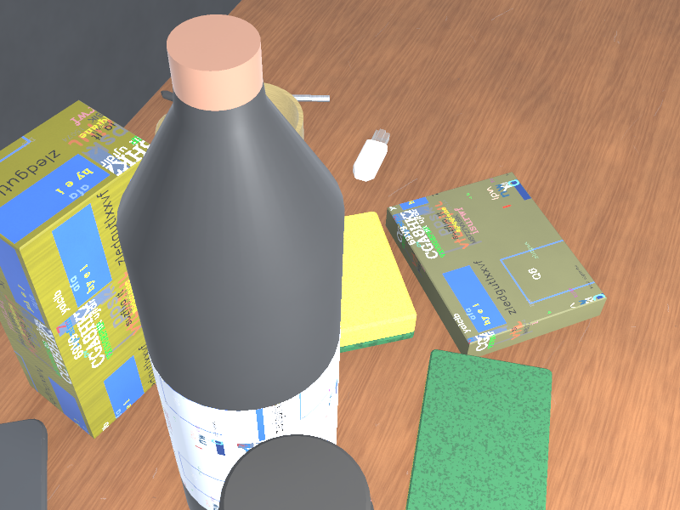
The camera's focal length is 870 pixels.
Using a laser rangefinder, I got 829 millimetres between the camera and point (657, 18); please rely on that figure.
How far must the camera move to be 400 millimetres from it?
That would be 429 millimetres.
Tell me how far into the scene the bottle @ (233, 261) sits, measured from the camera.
It's 306 millimetres away.
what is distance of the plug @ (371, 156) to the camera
It's 681 millimetres away.
